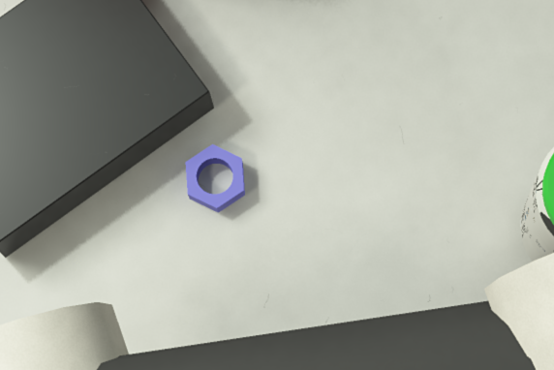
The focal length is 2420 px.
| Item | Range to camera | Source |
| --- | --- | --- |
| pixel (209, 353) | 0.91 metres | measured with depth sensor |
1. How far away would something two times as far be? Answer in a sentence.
That would be 1.82 metres.
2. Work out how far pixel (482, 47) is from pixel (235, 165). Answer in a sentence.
It comes to 0.138 metres.
